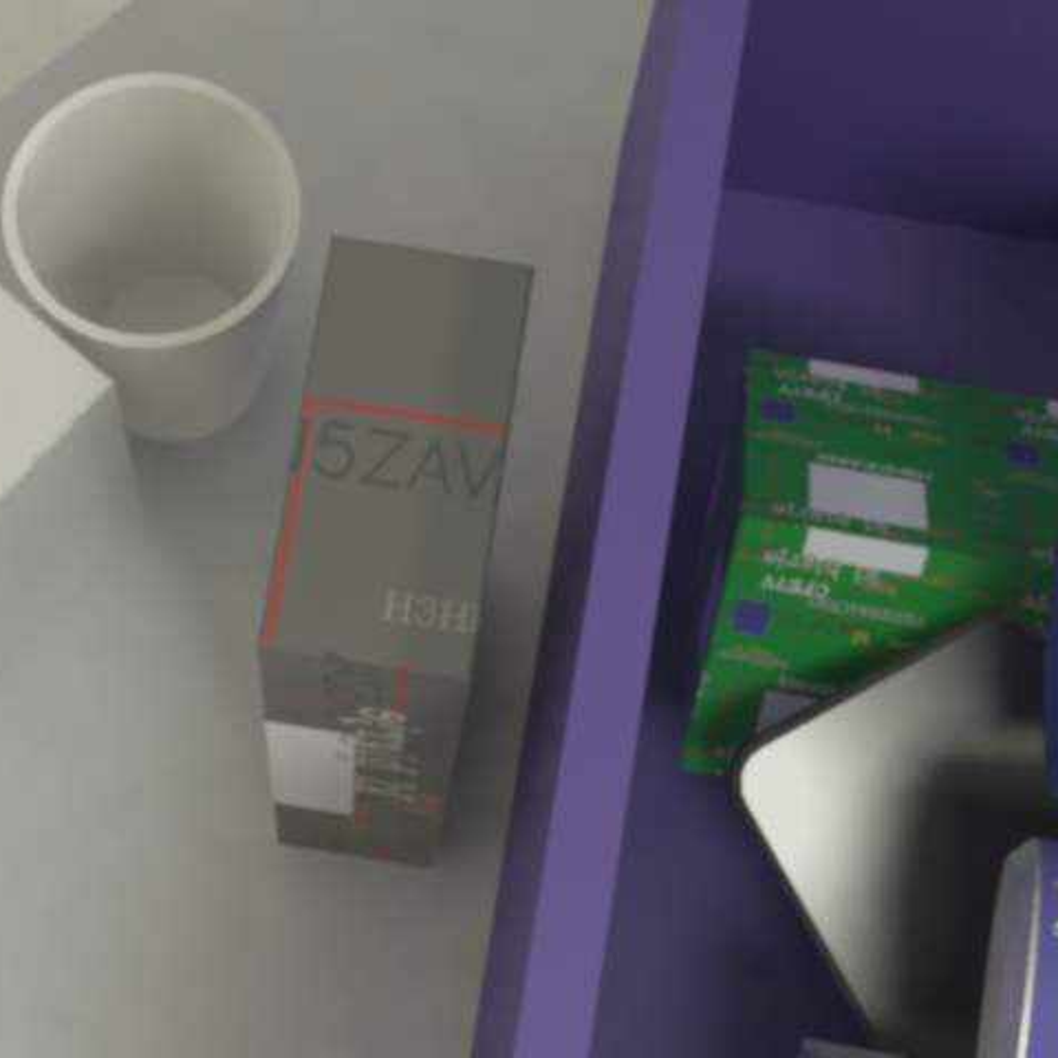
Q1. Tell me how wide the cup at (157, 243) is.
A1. Around 0.067 m.

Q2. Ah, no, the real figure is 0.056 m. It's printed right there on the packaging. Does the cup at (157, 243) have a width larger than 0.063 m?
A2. Nope.

